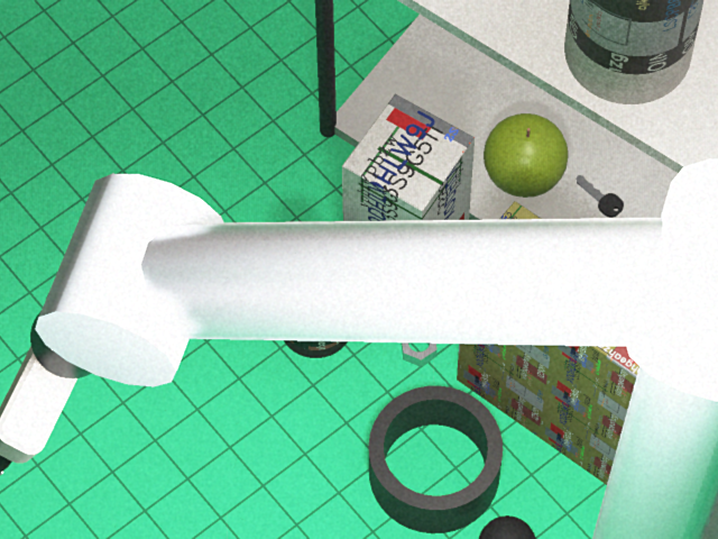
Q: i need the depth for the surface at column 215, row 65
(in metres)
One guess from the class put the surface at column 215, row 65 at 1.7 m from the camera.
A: 2.08 m
